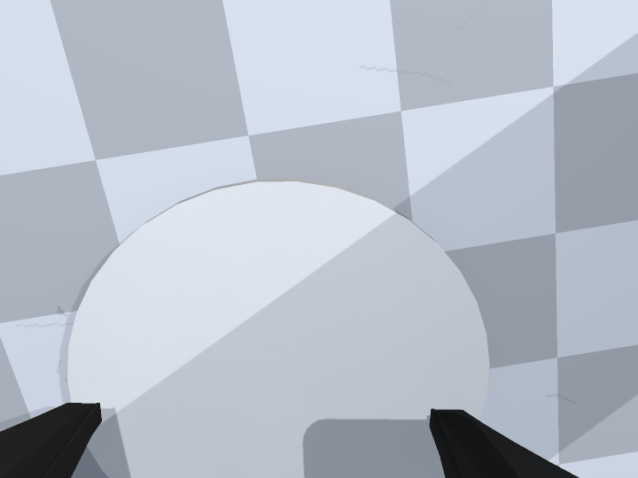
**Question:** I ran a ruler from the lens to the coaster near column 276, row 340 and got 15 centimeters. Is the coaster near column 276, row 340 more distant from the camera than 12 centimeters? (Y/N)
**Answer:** Y

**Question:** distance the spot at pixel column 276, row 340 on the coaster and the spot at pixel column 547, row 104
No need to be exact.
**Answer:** about 11 centimeters

